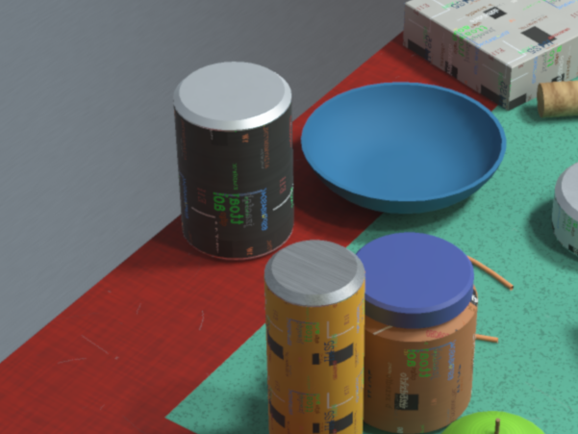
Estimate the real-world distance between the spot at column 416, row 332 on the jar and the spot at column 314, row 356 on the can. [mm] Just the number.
67
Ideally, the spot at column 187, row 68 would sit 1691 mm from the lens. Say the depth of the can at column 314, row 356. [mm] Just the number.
918
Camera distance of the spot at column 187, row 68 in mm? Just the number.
2595
